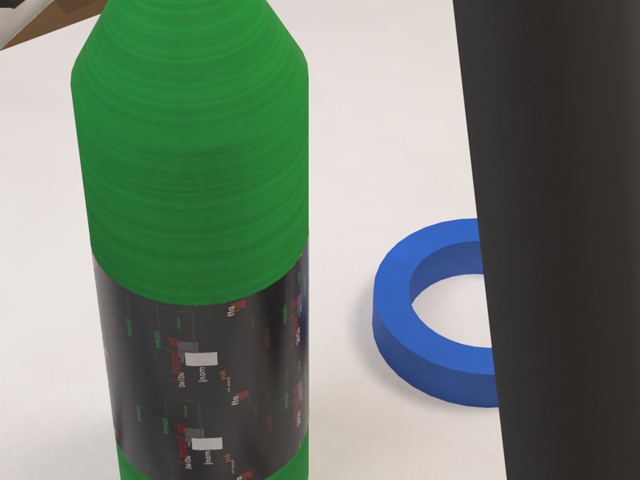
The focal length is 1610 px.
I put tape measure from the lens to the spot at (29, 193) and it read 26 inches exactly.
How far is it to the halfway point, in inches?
13 inches
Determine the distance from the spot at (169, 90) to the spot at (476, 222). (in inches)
roughly 9 inches
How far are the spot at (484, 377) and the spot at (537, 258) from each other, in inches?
roughly 11 inches
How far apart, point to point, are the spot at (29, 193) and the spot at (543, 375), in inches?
roughly 16 inches
